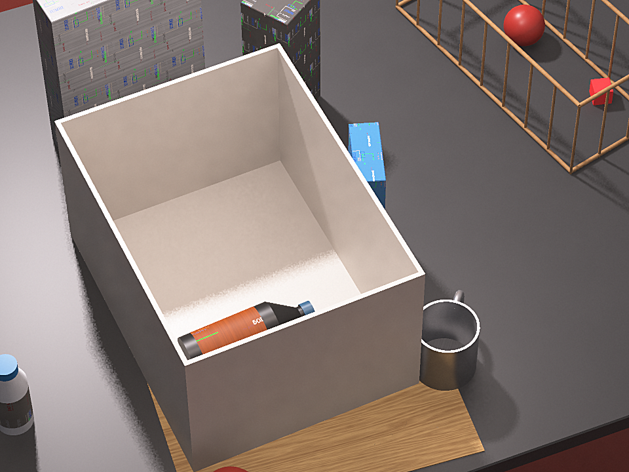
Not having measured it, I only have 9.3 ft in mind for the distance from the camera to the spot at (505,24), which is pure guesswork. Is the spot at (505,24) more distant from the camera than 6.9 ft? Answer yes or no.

yes

